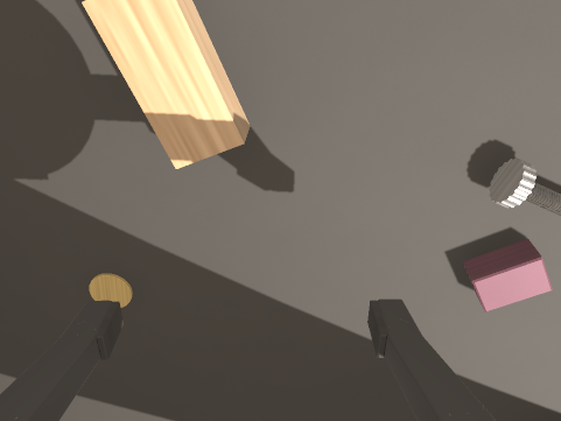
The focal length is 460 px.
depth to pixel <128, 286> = 23 cm
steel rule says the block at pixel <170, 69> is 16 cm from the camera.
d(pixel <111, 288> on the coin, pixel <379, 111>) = 16 cm
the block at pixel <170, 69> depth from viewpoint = 16 cm
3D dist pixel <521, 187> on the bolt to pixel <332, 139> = 8 cm
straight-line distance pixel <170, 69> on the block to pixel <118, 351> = 17 cm
